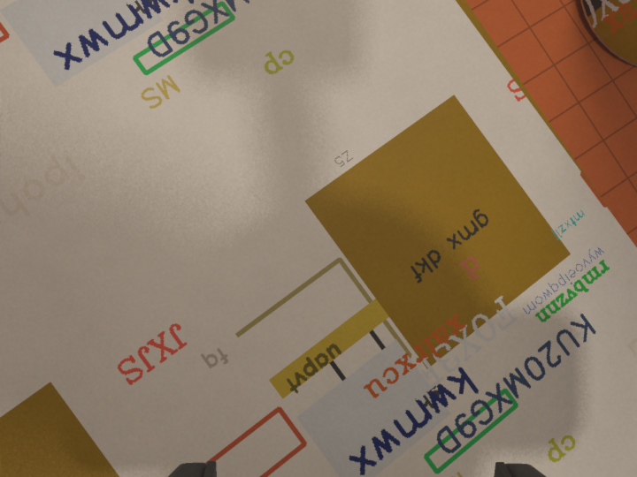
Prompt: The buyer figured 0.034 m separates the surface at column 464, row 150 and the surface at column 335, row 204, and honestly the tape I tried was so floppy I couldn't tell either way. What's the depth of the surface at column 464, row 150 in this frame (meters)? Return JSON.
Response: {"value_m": 0.165}

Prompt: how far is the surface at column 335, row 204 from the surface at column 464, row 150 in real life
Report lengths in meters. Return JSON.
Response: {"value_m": 0.045}

